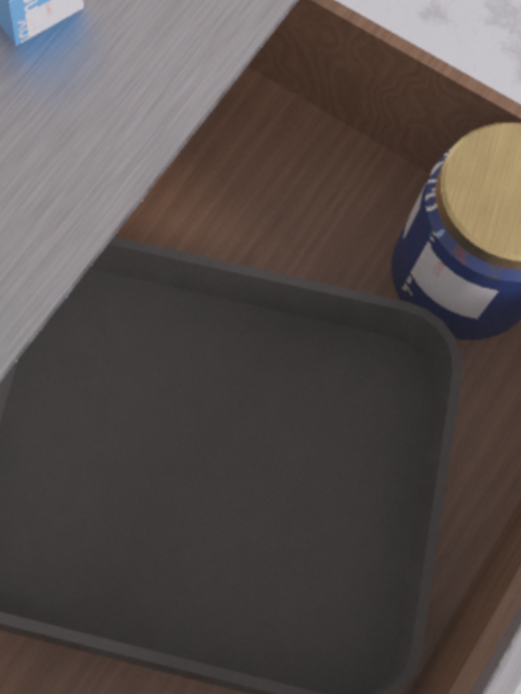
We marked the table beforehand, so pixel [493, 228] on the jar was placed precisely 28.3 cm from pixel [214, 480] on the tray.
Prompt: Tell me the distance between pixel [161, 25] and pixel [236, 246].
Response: 21.3 cm.

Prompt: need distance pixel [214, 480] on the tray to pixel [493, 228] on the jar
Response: 28.3 cm.

